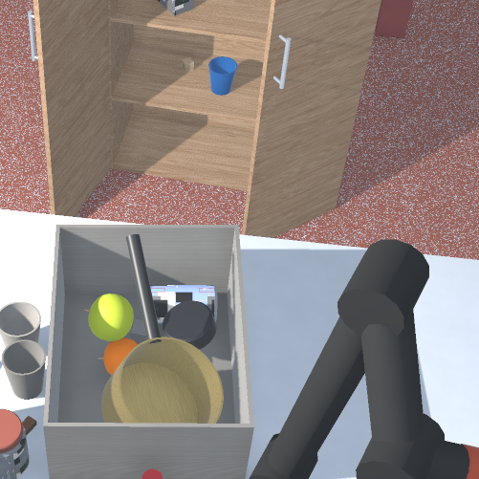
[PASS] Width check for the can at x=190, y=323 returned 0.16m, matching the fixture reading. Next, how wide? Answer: 0.16m
